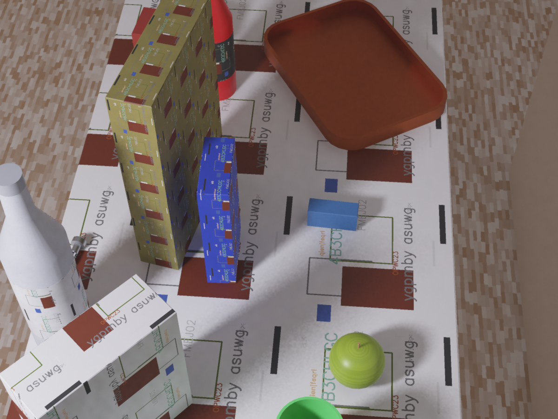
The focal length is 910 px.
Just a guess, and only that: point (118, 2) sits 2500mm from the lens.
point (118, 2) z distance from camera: 2841mm
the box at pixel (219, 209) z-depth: 1068mm
